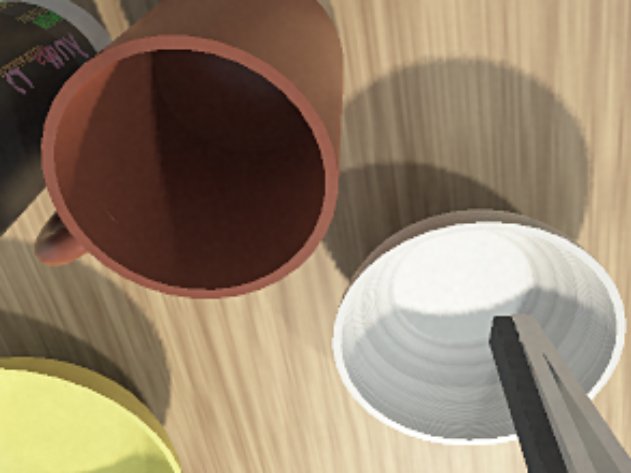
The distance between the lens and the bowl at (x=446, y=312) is 11 in.
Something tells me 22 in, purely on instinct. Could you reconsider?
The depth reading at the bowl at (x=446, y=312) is 11 in.
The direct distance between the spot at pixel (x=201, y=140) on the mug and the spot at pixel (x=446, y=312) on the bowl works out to 5 in.
